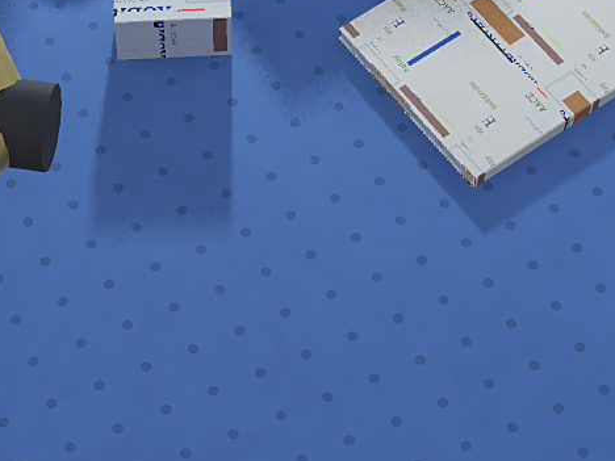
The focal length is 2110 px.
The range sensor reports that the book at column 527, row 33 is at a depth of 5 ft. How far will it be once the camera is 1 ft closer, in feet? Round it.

4 ft.

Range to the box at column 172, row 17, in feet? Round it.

5 ft.

